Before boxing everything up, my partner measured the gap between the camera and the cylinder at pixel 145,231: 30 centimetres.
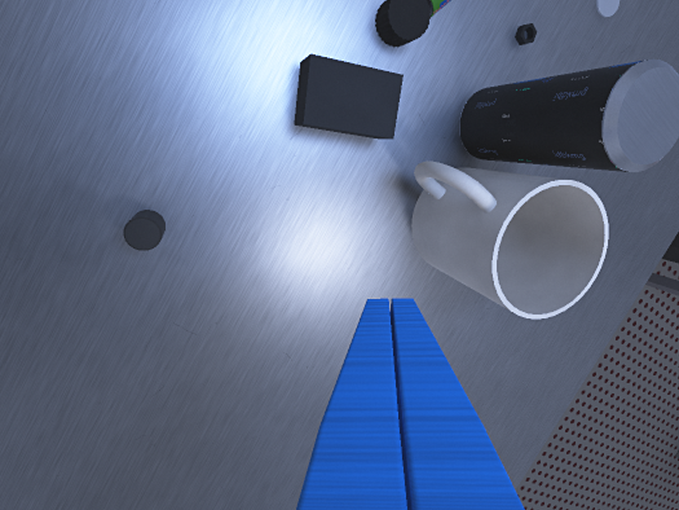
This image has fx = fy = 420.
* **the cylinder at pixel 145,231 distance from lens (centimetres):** 30
